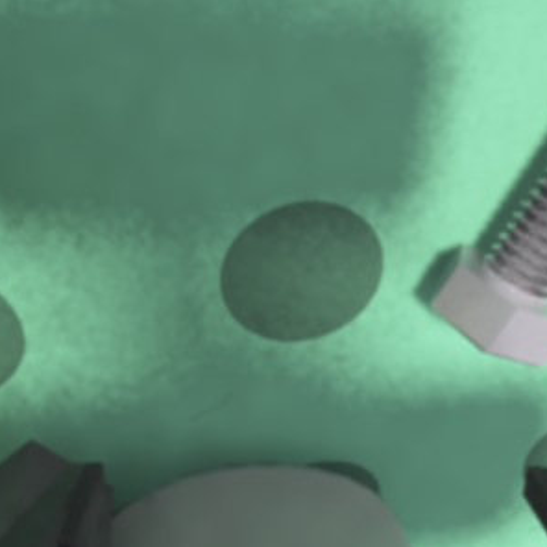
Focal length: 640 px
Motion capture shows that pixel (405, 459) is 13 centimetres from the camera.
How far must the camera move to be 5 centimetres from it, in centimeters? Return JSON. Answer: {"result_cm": 8}
